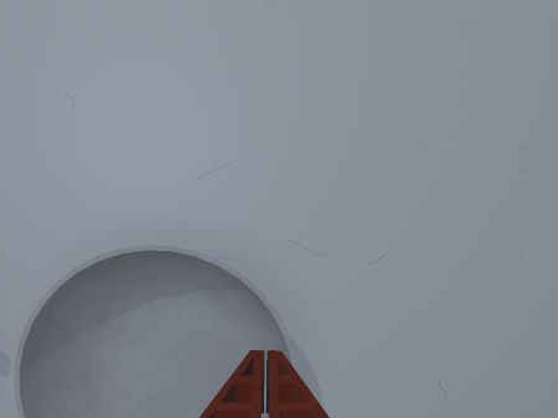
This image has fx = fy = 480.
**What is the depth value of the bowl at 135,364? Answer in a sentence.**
The depth of the bowl at 135,364 is 31.7cm.

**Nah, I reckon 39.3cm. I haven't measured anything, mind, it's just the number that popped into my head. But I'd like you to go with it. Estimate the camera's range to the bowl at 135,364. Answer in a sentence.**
The bowl at 135,364 sits 31.7cm from the camera.

